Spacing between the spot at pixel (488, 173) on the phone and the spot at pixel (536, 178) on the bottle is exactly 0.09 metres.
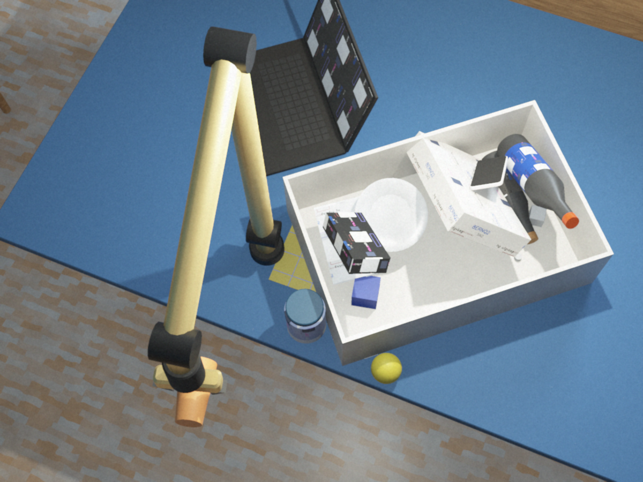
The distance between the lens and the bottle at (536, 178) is 1.66 metres.
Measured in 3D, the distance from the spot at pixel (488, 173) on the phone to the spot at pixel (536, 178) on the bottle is 0.09 metres.
